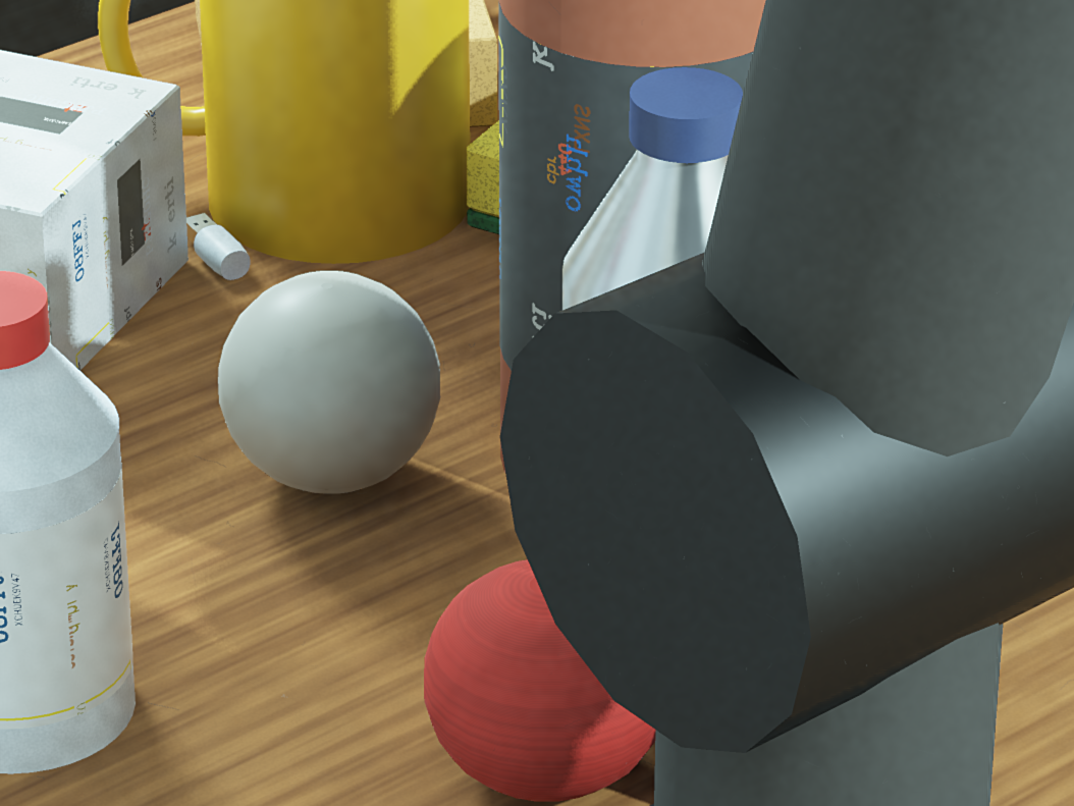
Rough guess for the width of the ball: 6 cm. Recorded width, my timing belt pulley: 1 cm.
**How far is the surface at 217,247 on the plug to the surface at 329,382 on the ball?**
16 cm or so.

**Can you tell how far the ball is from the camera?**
I'd say 122 cm.

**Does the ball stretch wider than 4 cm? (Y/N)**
Y.

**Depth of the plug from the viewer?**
About 136 cm.

